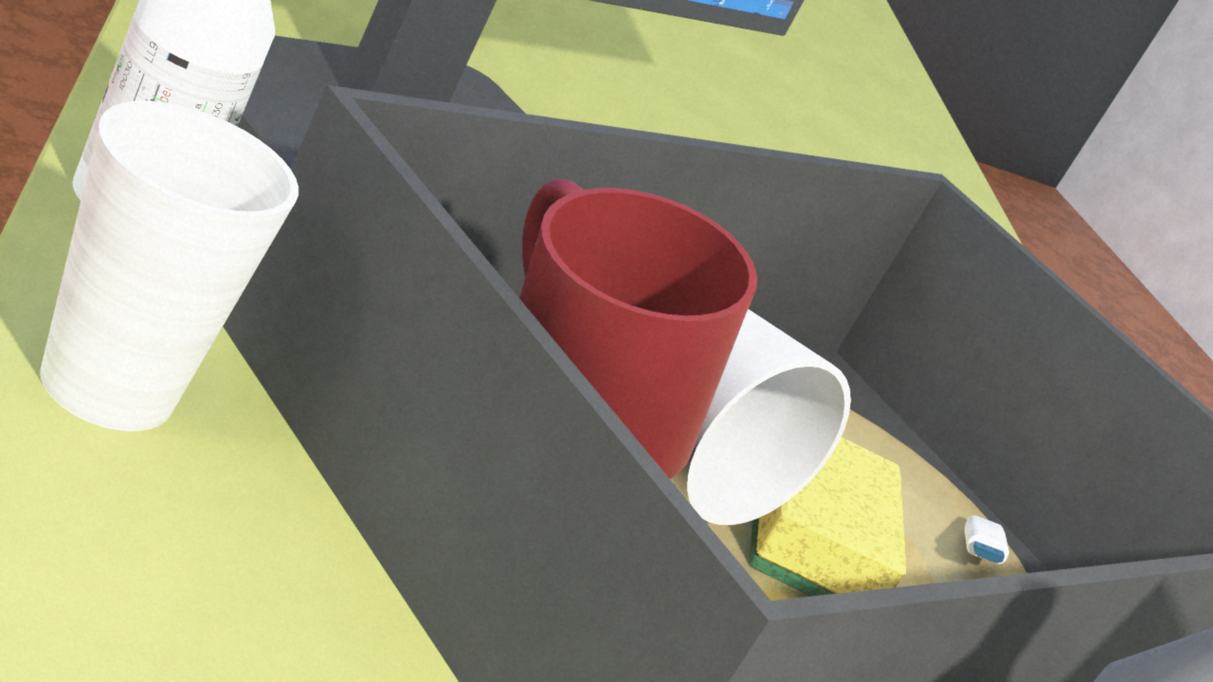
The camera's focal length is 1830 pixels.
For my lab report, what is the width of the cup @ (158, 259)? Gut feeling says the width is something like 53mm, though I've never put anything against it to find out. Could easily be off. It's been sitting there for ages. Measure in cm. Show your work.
Distance from the camera ≈ 65.6 cm
Edges: (69, 248), (243, 290)
Span in the image = √((243 - 69)² + (290 - 248)²) = 179 px
Actual span = distance from the camera · span in the image / focal length = 65.6 · 179 / 1830 = 6.4 cm
